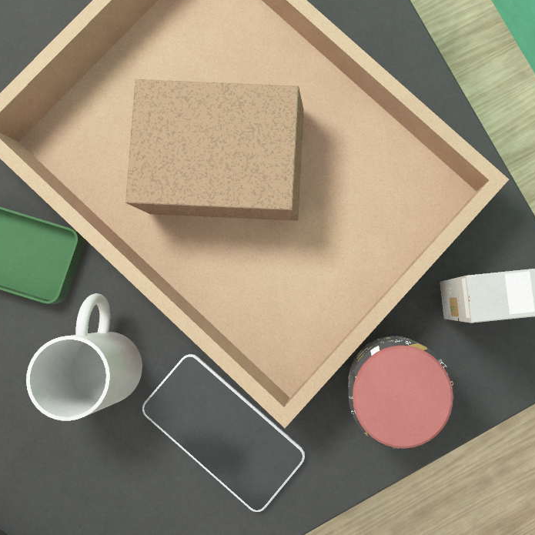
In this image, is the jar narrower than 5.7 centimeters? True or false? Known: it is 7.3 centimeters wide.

False

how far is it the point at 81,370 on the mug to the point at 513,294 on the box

Roughly 36.1 centimeters

